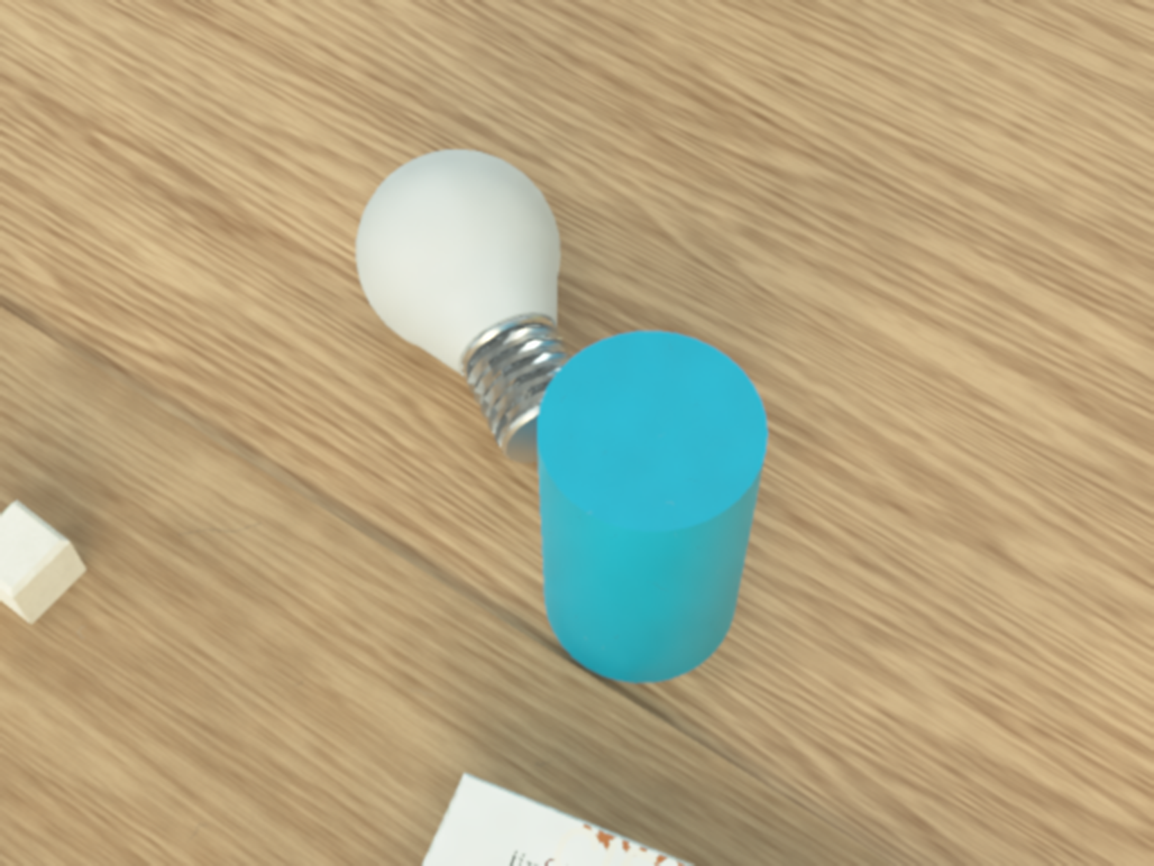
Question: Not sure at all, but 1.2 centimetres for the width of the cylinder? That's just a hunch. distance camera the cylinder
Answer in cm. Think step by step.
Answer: Actual span ≈ 4.3 cm
Edges: (541, 506), (754, 506)
Span in pixels = 754 − 541 = 213 px
Focal length ≈ 1720 px
Distance from the camera = focal length × actual span / span in pixels = 1720 × 4.3 / 213 = 34.7 cm
